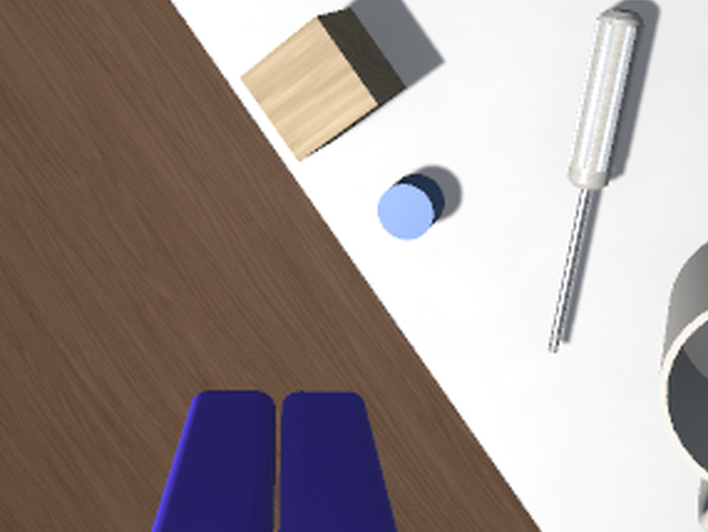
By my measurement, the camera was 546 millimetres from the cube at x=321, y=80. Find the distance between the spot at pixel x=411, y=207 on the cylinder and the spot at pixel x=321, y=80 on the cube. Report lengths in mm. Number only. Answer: 91
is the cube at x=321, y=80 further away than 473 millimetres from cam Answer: yes
